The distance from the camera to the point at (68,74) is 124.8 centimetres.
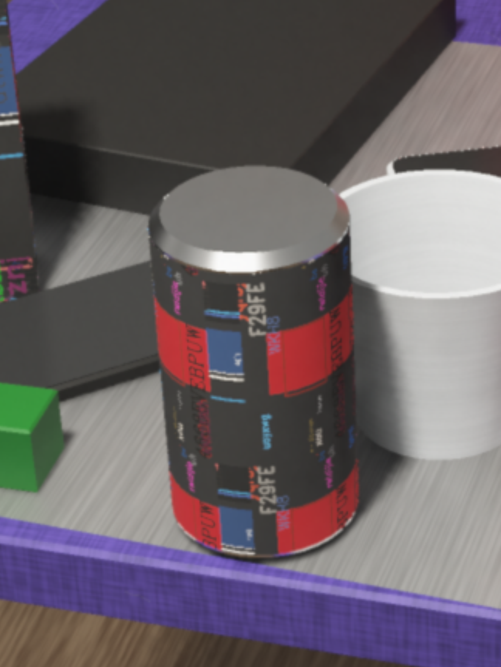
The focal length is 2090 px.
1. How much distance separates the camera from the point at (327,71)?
That's 123.4 centimetres.
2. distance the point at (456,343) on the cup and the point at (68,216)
It comes to 33.2 centimetres.
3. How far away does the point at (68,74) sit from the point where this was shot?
124.8 centimetres from the camera.
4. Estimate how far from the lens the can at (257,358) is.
It's 85.3 centimetres away.
